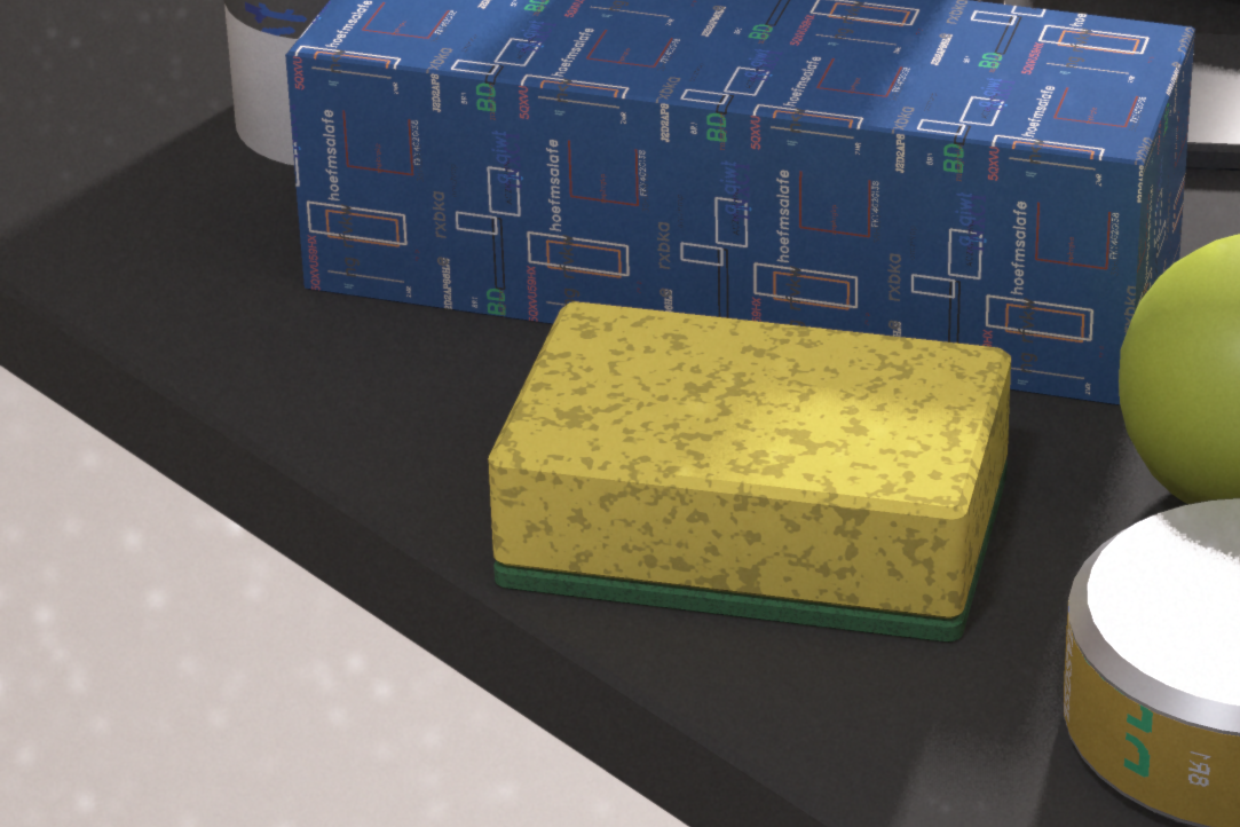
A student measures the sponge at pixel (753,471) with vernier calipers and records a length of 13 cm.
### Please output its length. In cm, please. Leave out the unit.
13

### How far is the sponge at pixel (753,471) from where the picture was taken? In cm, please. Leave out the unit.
93

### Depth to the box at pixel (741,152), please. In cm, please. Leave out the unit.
101

